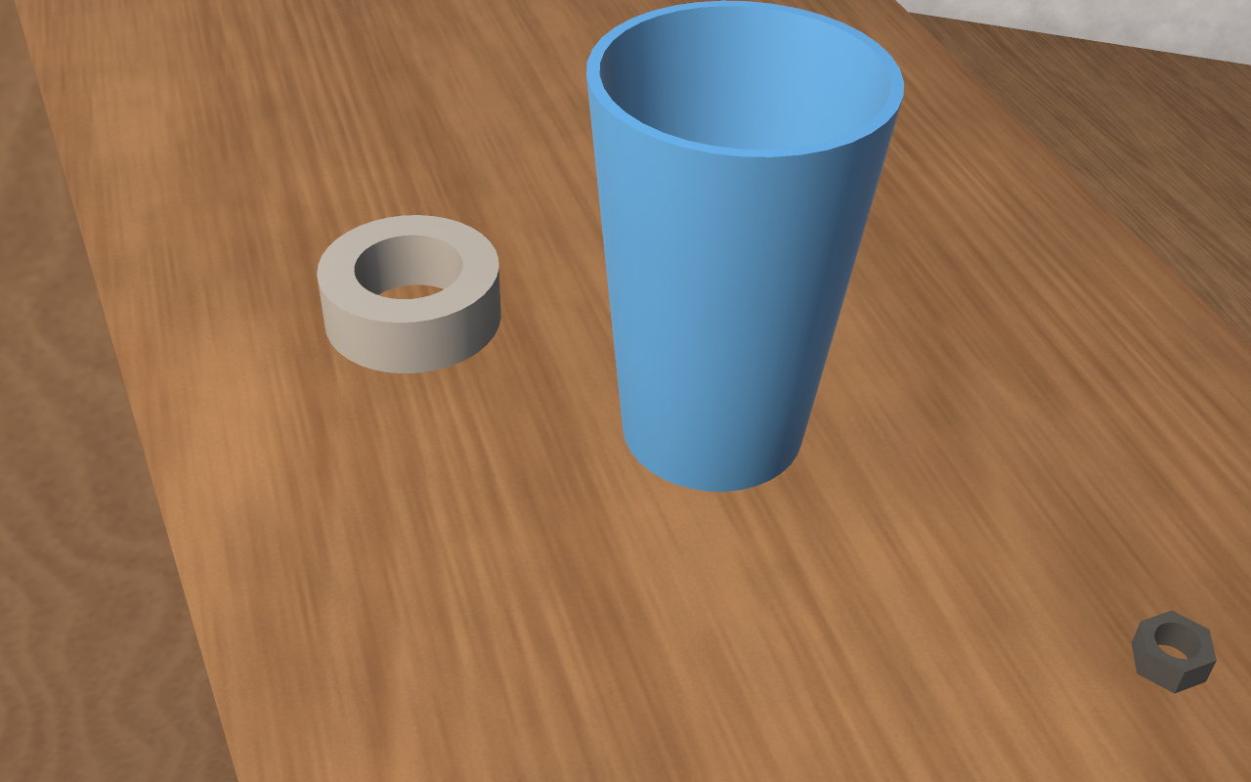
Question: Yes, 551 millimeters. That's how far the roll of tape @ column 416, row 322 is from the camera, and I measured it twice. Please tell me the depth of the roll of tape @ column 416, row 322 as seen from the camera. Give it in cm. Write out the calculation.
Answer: Depth ≈ 55.1 cm, as given
No estimate is needed, so the answer is 55.1 cm.
